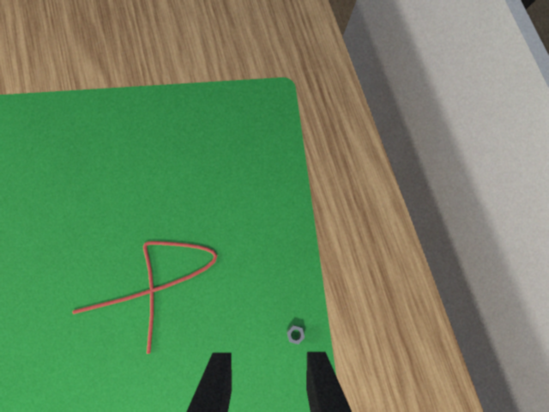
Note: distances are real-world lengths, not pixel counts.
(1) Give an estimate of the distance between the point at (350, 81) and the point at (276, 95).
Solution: Between the point at (350, 81) and the point at (276, 95), the distance is 11.5 centimeters.
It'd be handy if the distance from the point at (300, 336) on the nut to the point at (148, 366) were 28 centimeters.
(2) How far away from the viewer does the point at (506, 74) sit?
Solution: The depth of the point at (506, 74) is 42.3 centimeters.
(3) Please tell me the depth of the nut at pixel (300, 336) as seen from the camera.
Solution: The depth of the nut at pixel (300, 336) is 39.7 centimeters.
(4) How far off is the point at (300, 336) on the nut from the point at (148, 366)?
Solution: The direct distance between the point at (300, 336) on the nut and the point at (148, 366) works out to 18.4 centimeters.
